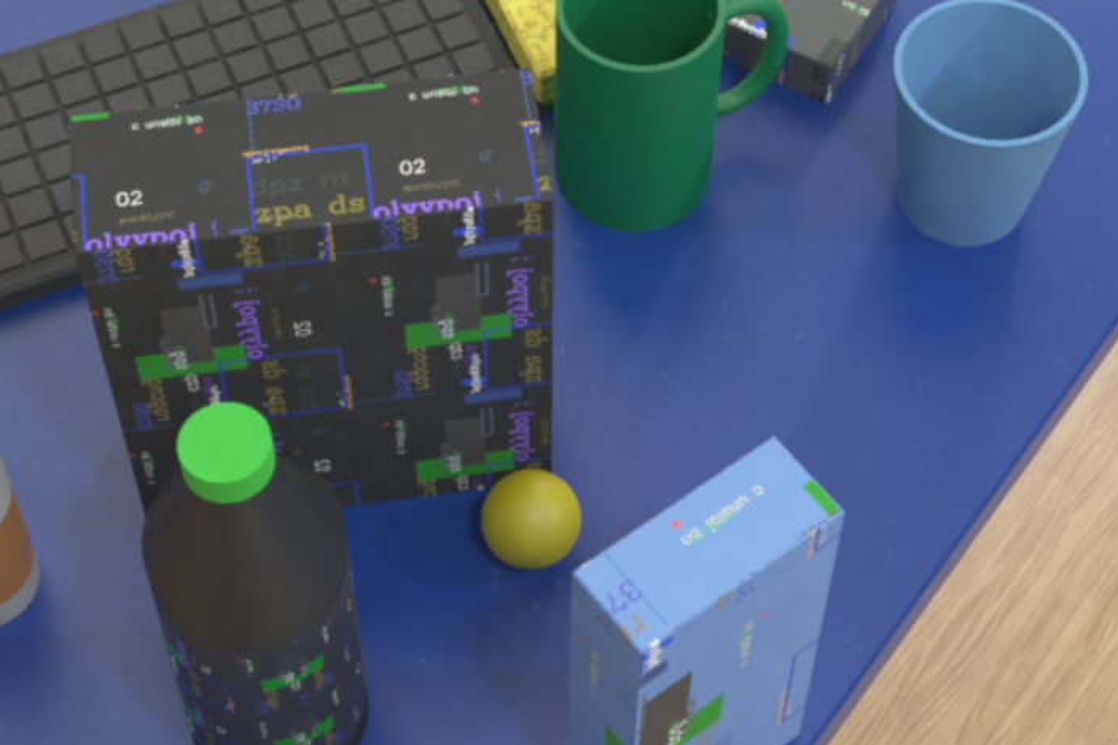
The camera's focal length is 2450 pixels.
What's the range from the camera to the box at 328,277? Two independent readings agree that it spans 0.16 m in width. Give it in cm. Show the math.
True span = 16.0 cm (your figure)
Edge pixels: (95, 323), (551, 274)
Span in the image = sqrt((551 - 95)^2 + (323 - 274)^2) = 459 px
Distance from the camera = focal length * true span / span in the image = 2450 * 16.0 / 459 = 85.4 cm
